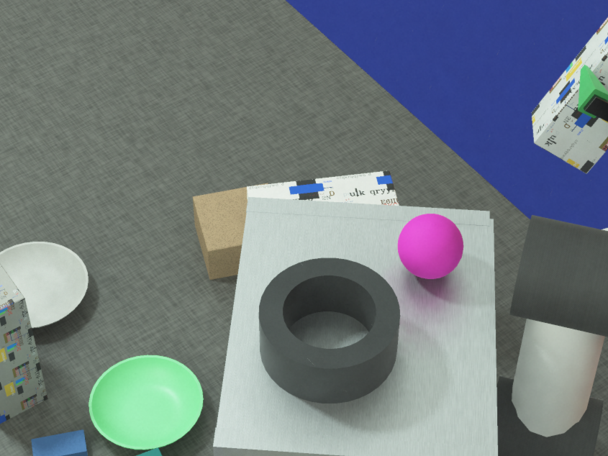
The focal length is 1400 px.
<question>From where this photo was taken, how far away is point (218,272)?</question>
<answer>The camera sees point (218,272) at a depth of 1.617 metres.</answer>
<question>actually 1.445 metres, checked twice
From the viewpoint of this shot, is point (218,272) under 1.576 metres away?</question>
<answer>yes</answer>
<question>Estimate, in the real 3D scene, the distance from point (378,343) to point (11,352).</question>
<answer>The 3D distance between point (378,343) and point (11,352) comes to 0.423 metres.</answer>
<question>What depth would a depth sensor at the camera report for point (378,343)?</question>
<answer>The camera sees point (378,343) at a depth of 0.996 metres.</answer>
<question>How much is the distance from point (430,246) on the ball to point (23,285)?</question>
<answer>Between point (430,246) on the ball and point (23,285), the distance is 0.546 metres.</answer>
